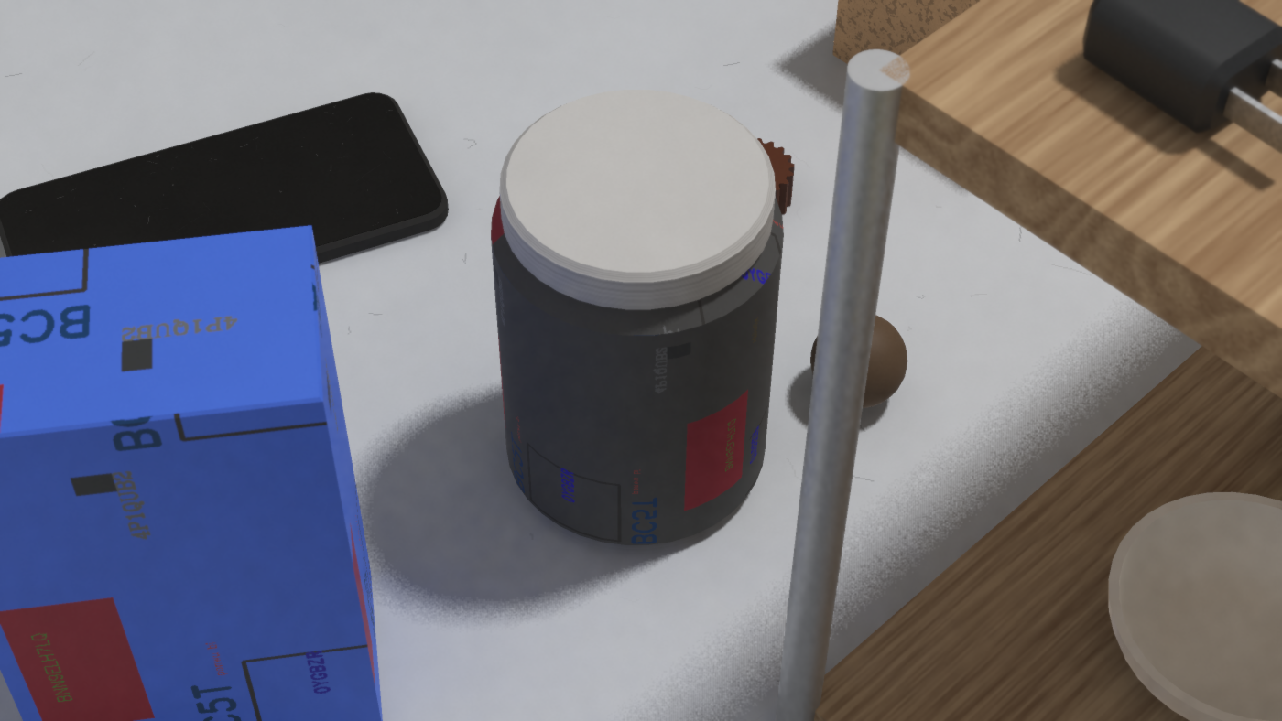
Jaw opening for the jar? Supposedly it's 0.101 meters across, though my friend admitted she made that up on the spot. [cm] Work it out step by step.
Distance: about 58.2 cm
Endpoints: (496, 317), (776, 317)
Span in the image = 776 - 496 = 280 px
Focal length: about 1980 px
Physical span = distance * span in the image / focal length = 58.2 * 280 / 1980 = 8.2 cm
